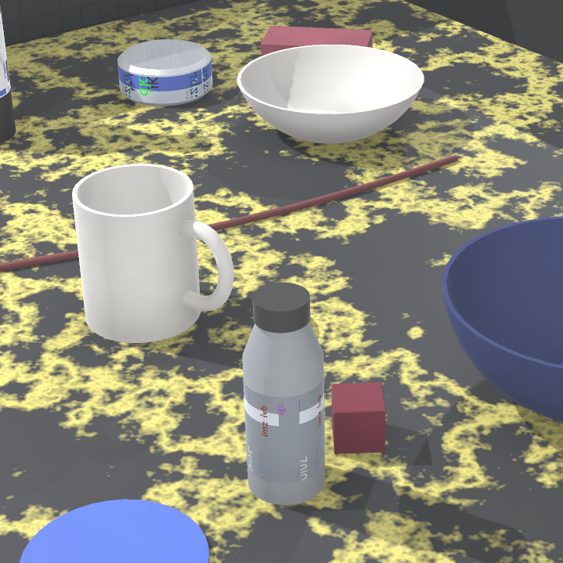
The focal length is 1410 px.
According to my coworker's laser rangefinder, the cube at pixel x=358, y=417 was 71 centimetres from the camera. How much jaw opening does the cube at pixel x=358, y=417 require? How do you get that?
Distance from the camera ≈ 71.0 cm (given)
Opposite edges: (332, 419), (385, 417)
Size in the image = √((385 − 332)² + (419 − 417)²) = 53 px
Actual size = distance from the camera × size in the image ÷ focal length = 71.0 × 53 ÷ 1410 = 2.7 cm
